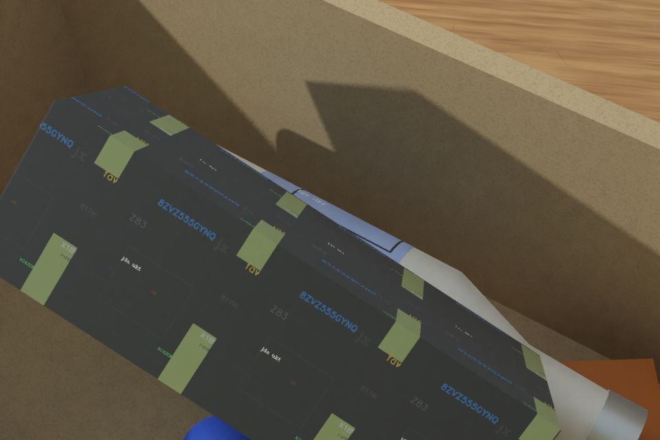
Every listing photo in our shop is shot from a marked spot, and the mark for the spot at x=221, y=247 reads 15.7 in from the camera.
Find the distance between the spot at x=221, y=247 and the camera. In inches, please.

15.7 in

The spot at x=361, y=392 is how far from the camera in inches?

15.9 in

